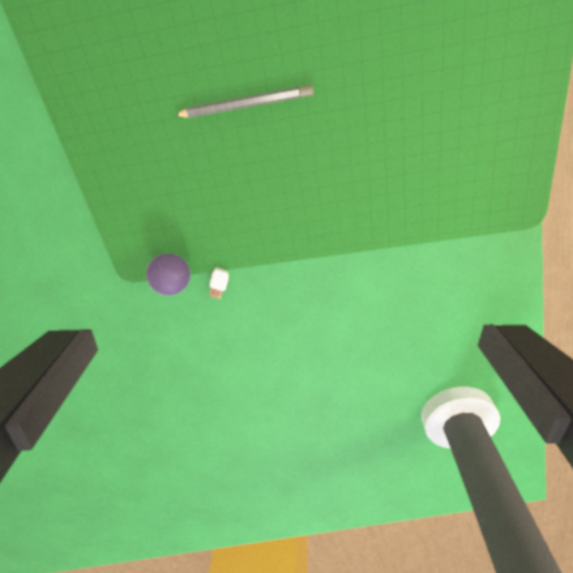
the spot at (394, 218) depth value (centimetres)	37.2
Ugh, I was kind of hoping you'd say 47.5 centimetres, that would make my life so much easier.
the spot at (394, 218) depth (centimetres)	37.2
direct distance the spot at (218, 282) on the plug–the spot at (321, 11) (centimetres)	25.3
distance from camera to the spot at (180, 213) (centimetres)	37.9
